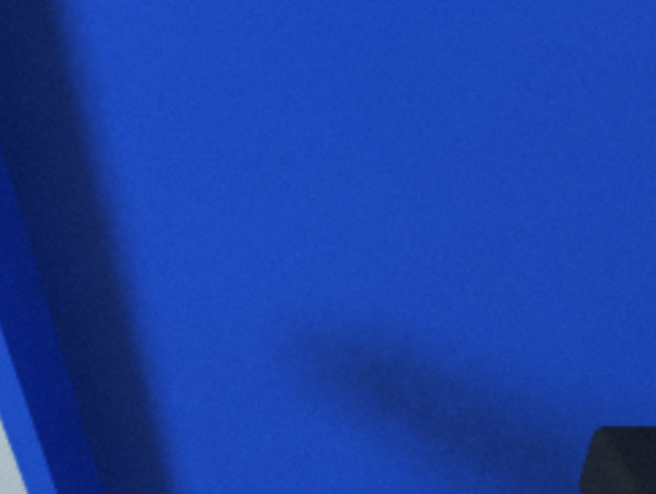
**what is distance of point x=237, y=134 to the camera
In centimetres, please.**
About 15.4 centimetres

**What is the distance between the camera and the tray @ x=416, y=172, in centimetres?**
About 16 centimetres

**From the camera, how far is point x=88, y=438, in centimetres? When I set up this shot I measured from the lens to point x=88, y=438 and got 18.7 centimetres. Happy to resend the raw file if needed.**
18.7 centimetres

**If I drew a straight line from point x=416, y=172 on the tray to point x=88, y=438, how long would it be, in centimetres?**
About 10.1 centimetres

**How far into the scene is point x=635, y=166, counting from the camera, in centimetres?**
About 15.7 centimetres

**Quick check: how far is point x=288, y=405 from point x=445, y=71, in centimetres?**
About 8.4 centimetres

